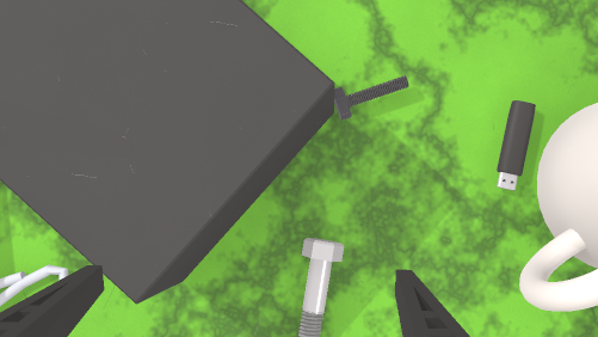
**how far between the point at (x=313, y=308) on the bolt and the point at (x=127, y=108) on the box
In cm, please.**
11.3 centimetres

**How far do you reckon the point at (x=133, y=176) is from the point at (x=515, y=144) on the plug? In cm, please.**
16.2 centimetres

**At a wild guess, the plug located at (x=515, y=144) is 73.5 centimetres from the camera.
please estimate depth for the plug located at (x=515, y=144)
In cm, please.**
24.9 centimetres

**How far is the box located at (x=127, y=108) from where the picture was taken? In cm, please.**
20.2 centimetres

